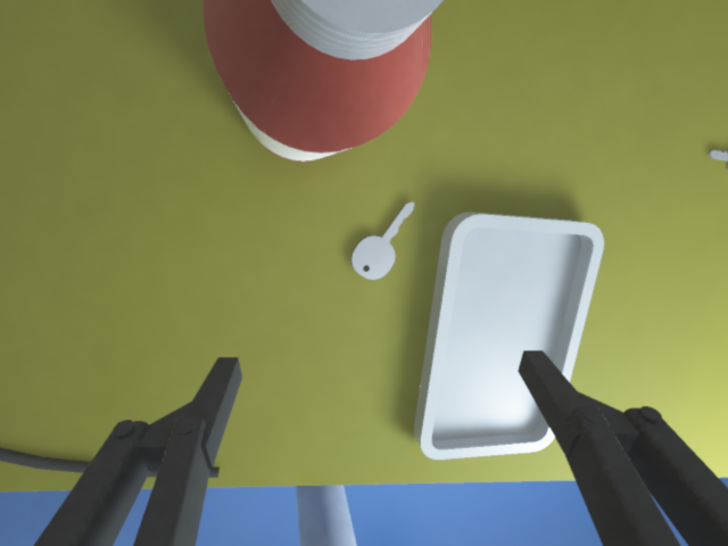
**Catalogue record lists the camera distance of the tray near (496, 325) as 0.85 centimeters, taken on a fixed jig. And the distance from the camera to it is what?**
I think there's been a mix-up: it looks like 25 centimeters, not 0.85 centimeters.

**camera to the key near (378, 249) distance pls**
Approximately 21.7 centimeters.

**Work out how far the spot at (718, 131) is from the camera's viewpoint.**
Looks like 25.4 centimeters.

